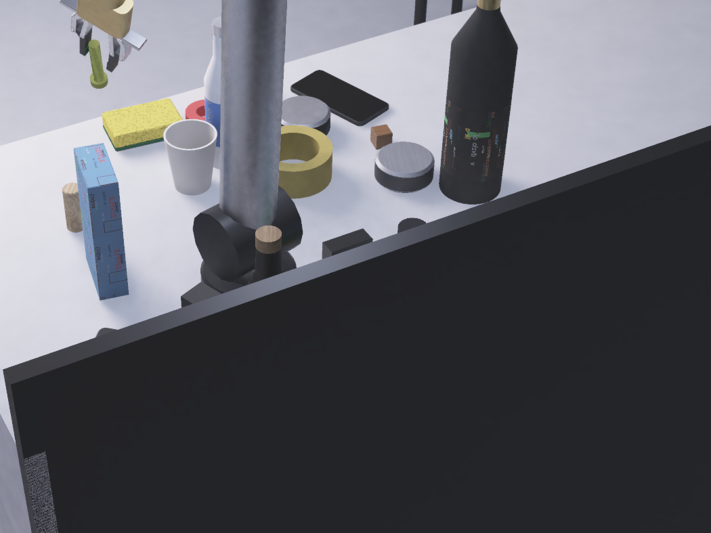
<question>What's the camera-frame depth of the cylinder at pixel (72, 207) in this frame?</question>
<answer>197 centimeters</answer>
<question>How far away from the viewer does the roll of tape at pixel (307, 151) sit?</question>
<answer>210 centimeters</answer>
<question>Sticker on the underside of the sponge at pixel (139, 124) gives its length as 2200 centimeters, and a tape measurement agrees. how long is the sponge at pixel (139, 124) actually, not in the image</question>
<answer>I think there's been a mix-up: it looks like 11 centimeters, not 2200 centimeters.</answer>
